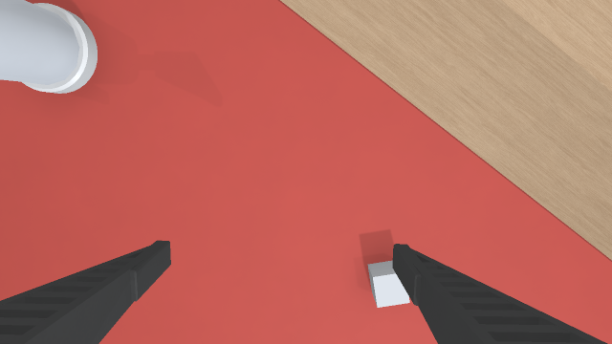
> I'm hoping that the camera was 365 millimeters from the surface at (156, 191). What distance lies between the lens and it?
411 millimeters
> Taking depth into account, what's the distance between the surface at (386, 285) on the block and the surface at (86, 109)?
382 millimeters
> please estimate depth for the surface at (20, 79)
334 millimeters
